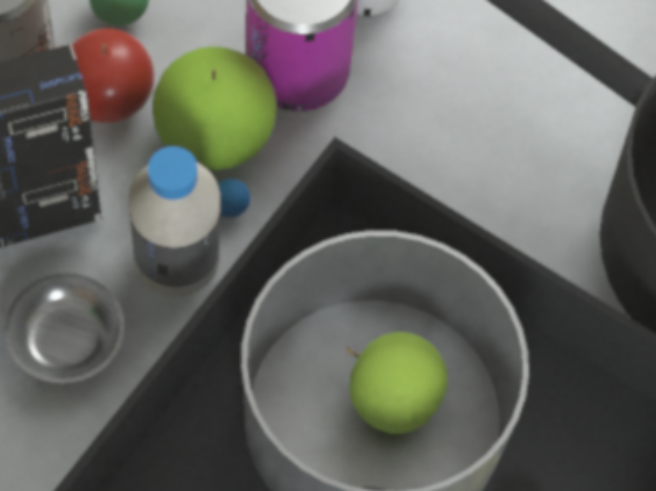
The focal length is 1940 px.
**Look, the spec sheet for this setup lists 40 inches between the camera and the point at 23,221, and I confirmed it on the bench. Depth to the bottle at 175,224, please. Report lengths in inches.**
37.8 inches

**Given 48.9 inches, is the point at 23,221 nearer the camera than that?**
Yes

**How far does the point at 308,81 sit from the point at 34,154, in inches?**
6.6 inches

